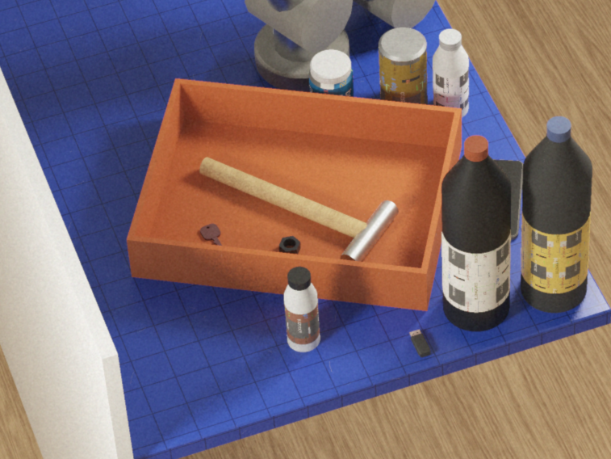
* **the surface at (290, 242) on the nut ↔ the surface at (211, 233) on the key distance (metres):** 0.1
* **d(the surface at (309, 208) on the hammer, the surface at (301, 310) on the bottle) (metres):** 0.2
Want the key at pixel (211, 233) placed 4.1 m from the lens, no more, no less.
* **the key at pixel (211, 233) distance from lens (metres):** 3.9
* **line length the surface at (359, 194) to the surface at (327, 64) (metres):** 0.2
